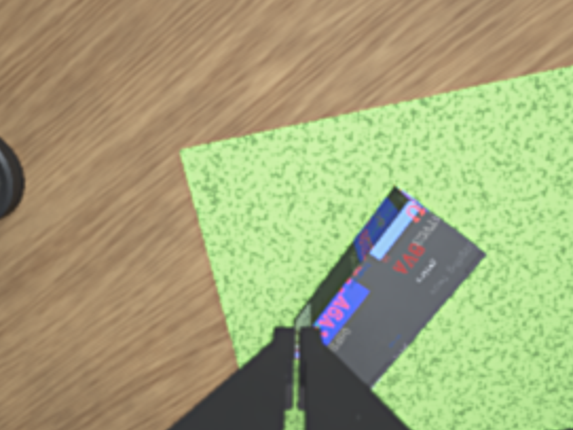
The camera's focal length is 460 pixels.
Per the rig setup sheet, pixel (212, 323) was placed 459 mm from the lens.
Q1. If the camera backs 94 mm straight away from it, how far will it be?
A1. 553 mm

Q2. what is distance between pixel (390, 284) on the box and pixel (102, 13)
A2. Approximately 329 mm

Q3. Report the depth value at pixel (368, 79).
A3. Approximately 400 mm

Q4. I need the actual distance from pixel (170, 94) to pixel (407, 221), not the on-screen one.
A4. Approximately 232 mm

